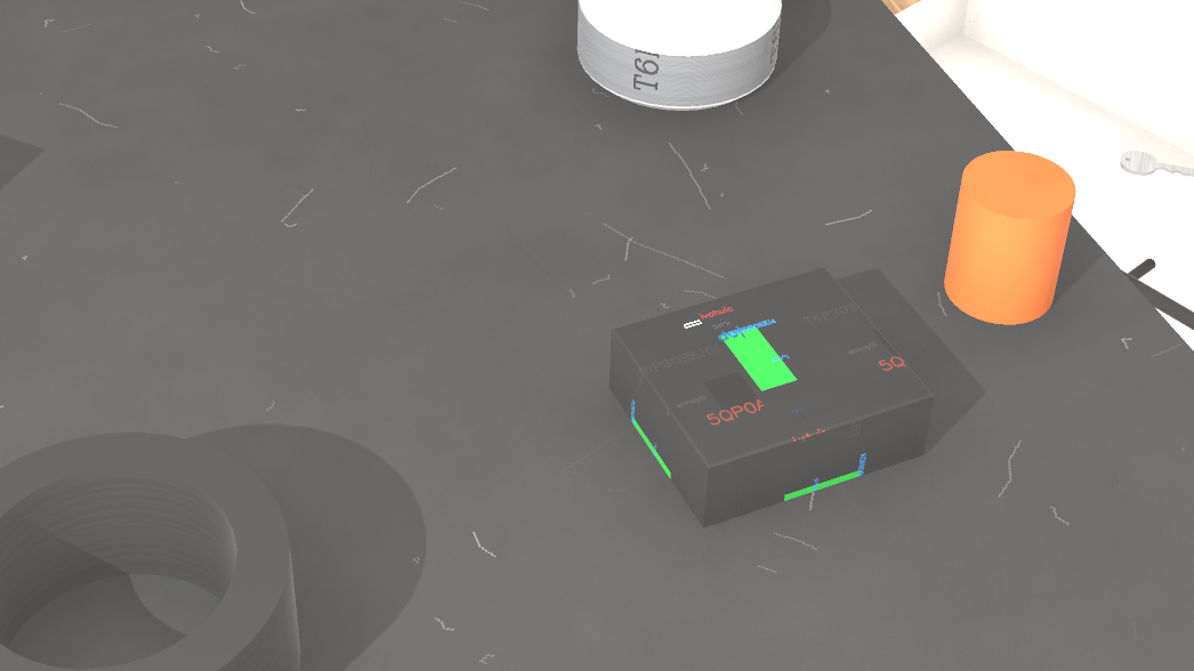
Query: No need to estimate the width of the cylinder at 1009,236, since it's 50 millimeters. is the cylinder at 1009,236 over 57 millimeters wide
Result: no
